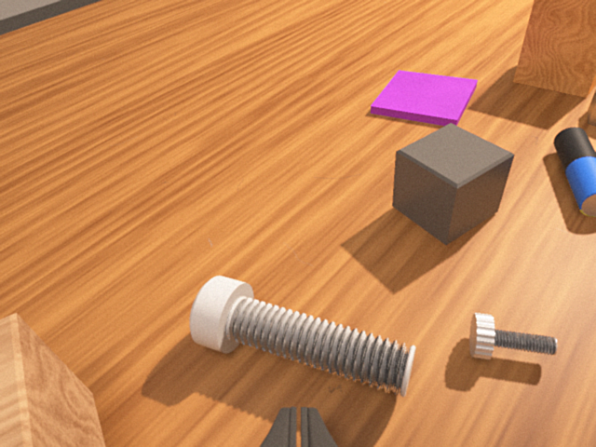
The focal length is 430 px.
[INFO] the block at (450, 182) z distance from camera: 16.1 cm
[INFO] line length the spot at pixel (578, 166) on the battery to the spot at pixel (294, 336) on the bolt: 15 cm
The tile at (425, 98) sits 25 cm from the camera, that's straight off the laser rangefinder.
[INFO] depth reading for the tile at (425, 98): 25 cm
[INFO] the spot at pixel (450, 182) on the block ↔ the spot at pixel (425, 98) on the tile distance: 11.4 cm
